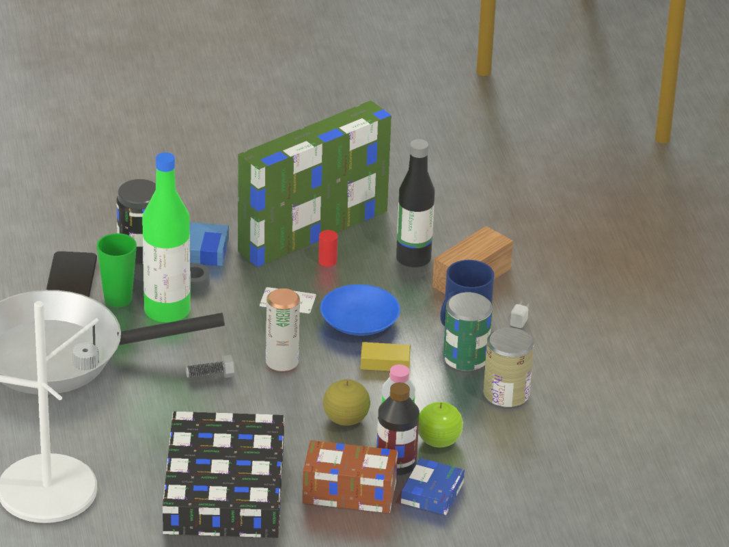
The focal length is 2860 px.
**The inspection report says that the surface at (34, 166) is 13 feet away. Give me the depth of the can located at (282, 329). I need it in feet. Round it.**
12 feet

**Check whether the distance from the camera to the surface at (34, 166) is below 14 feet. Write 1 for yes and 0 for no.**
1

